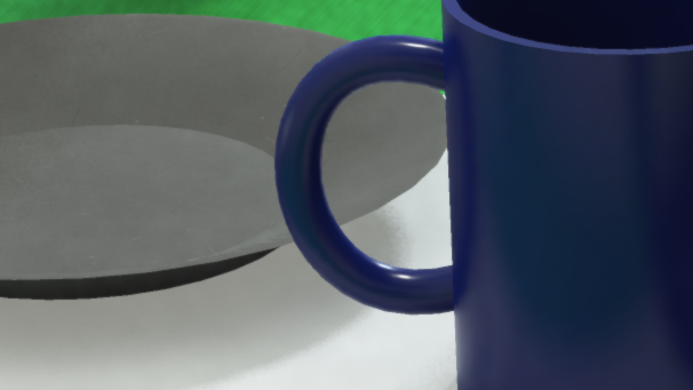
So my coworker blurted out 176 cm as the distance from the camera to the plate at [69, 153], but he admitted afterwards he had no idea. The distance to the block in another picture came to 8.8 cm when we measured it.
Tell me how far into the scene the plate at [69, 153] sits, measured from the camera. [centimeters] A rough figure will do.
135 cm.
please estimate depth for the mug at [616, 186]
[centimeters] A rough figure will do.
116 cm.
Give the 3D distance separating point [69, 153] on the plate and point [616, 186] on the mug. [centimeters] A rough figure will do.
23 cm.
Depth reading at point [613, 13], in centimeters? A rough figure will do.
123 cm.
